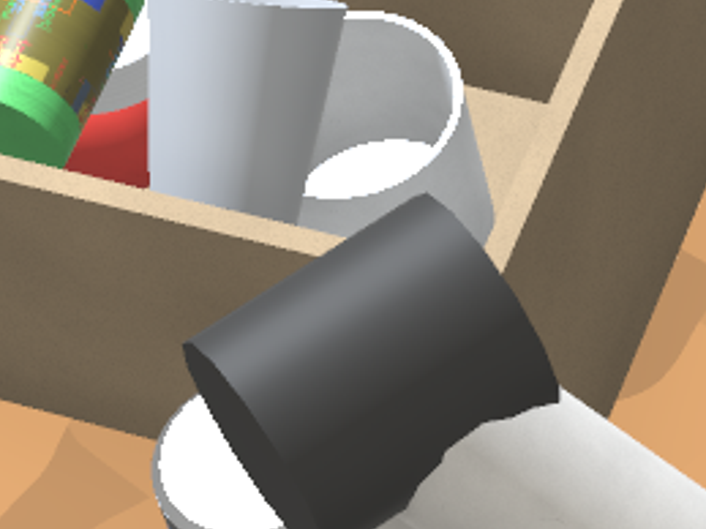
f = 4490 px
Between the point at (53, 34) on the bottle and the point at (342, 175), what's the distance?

0.16 m.

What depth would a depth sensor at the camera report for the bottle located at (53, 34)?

1.69 m.

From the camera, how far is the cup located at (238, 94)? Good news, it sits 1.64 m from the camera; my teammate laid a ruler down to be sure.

1.64 m.

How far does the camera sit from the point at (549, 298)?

1.62 m.

